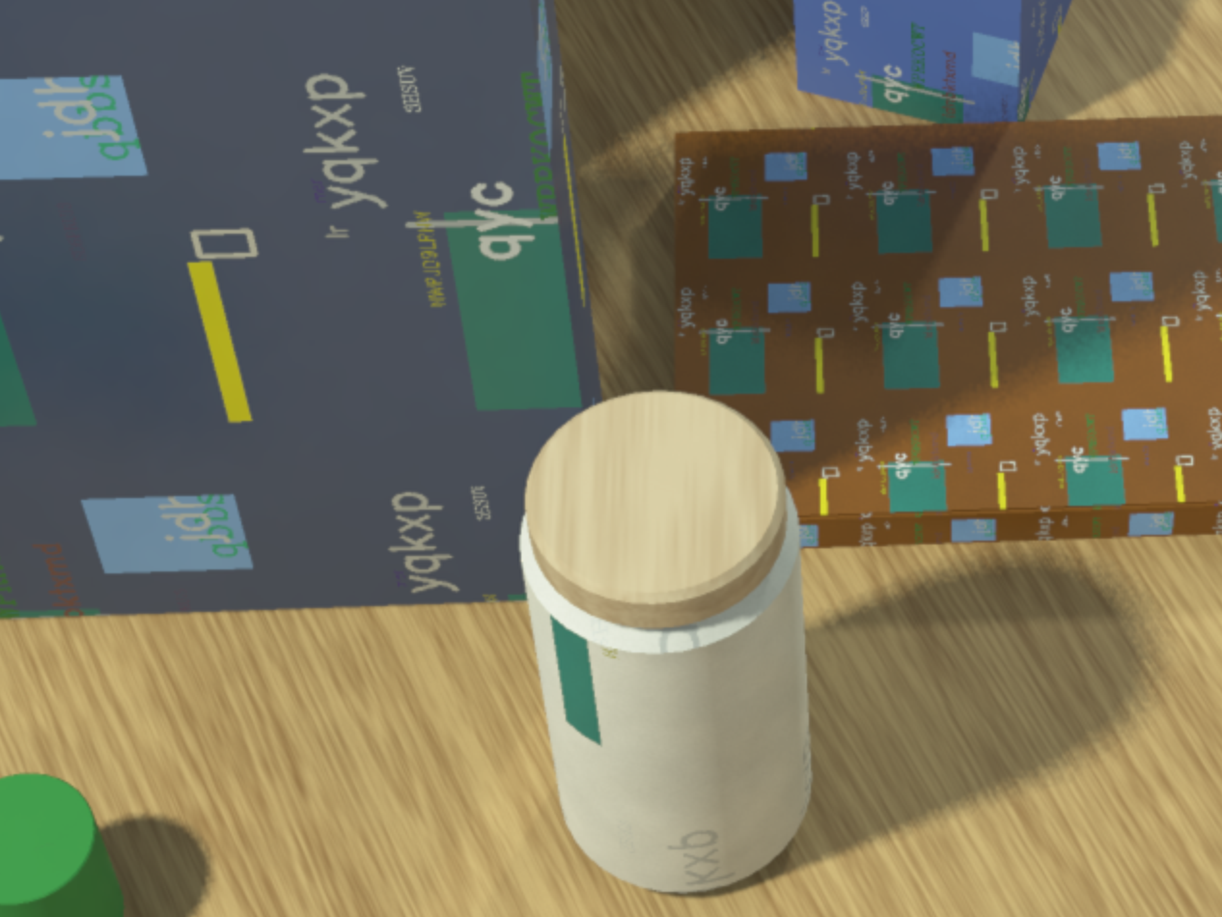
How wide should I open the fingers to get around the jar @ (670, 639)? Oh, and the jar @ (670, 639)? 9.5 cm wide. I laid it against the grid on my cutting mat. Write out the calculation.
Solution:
True size = 9.5 cm (given)
So the width is 9.5 cm.
